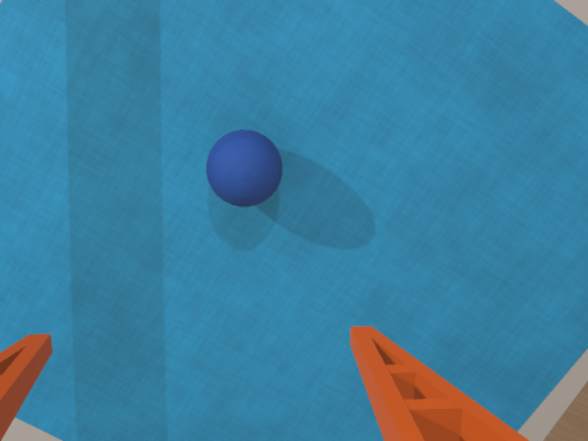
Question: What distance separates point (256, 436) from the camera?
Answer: Maybe 42.6 centimeters.

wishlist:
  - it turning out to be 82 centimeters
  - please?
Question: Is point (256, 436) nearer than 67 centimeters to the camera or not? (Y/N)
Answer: Y

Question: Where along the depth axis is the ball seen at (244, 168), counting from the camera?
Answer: Roughly 33.5 centimeters from the viewpoint.

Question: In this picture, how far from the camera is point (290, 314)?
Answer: Around 40.5 centimeters.

